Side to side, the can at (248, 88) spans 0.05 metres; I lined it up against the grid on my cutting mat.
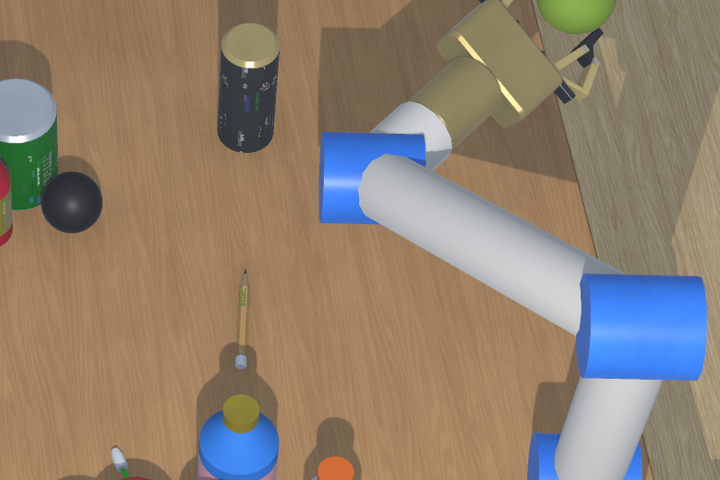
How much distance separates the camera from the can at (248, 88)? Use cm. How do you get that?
Real size ≈ 5.0 cm (given)
Opposite edges: (219, 86), (276, 89)
Size in the image = √((276 − 219)² + (89 − 86)²) = 57 px
Focal length ≈ 3000 px
Distance = focal length × real size / size in the image = 3000 × 5.0 / 57 = 263.2 cm
